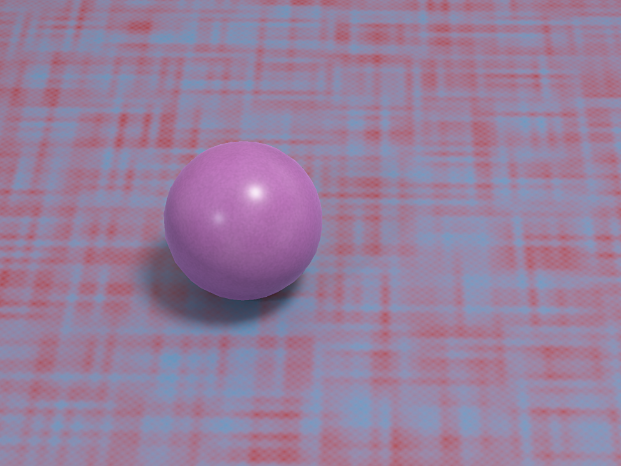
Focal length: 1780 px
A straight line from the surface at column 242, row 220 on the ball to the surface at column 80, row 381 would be 56 millimetres long.
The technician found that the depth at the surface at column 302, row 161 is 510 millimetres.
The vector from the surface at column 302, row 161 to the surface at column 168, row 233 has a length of 71 millimetres.
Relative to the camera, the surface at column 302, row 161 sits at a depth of 510 millimetres.
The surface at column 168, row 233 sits 451 millimetres from the camera.
